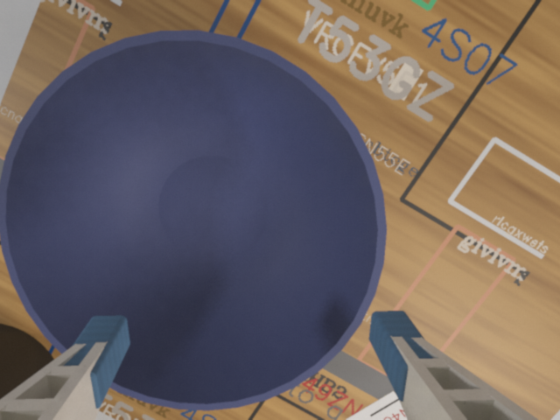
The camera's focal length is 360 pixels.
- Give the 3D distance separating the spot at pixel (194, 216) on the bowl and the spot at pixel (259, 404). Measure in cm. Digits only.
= 11.3
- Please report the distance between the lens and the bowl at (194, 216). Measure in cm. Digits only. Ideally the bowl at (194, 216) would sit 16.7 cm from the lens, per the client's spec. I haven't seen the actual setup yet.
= 17.4
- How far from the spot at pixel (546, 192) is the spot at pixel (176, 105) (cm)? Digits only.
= 17.4
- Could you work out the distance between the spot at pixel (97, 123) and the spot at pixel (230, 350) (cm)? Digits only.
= 11.2
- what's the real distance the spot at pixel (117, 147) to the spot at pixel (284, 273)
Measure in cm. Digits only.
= 9.5
